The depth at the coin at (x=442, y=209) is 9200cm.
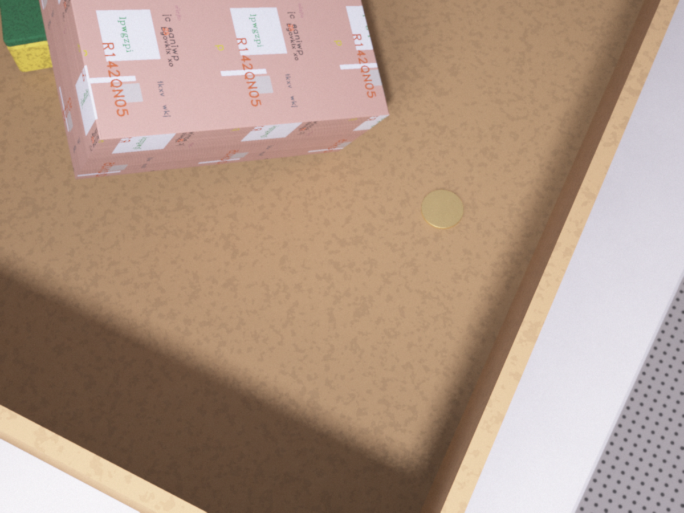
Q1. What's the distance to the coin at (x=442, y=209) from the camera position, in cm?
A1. 9200cm can't be right. It looks like about 50.8cm.

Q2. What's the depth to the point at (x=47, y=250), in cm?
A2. 49.7cm

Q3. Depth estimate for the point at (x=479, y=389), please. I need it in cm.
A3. 40.3cm

